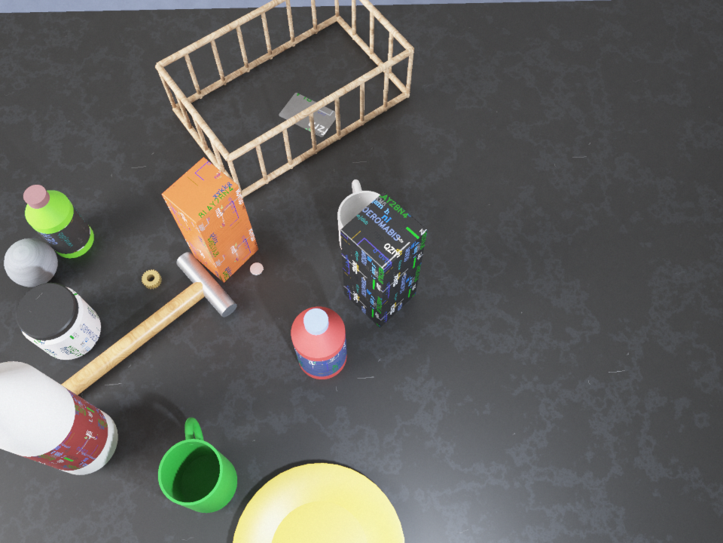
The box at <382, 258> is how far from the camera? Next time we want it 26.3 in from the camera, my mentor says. Around 32.6 in
